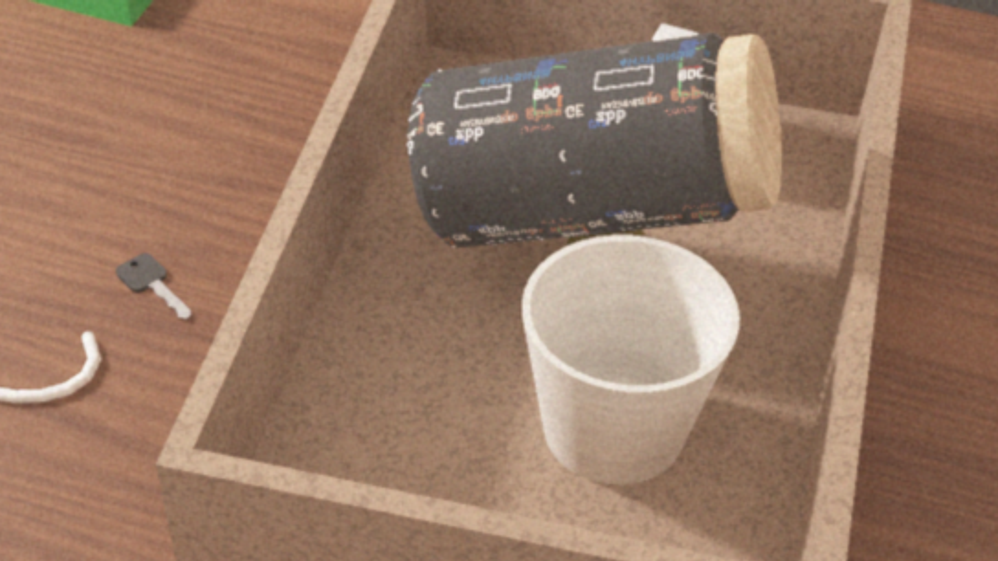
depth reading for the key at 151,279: 79.1 centimeters
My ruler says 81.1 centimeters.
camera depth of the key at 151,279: 81.1 centimeters
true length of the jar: 16.6 centimeters
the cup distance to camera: 75.3 centimeters
